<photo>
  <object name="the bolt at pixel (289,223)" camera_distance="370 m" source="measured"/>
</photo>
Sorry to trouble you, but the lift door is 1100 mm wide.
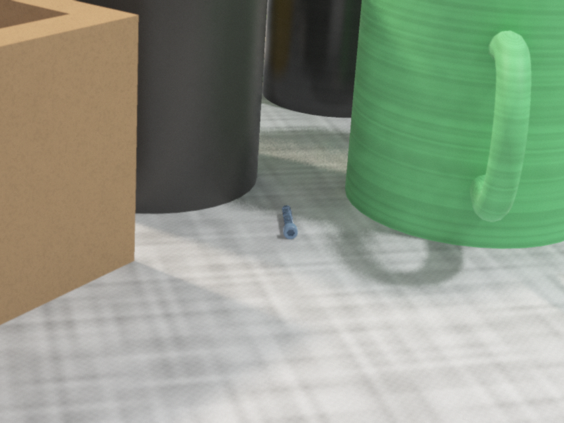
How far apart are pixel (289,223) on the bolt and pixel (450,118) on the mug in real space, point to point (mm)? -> 61 mm
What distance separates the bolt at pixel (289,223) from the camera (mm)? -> Roughly 368 mm. The 370 m figure must have the wrong number or unit.
